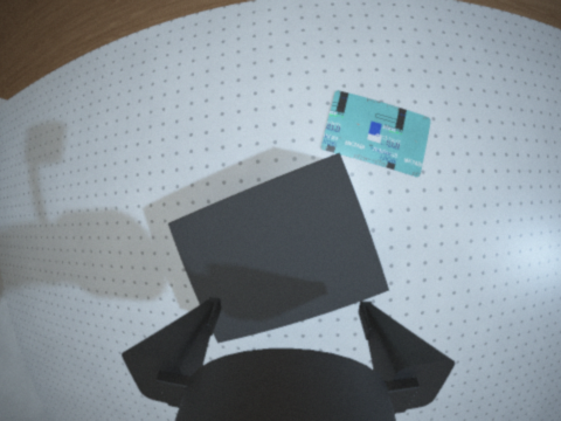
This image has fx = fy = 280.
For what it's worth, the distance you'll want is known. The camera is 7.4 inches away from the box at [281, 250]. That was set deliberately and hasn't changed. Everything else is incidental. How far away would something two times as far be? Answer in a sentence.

That comes to 14.8 inches.

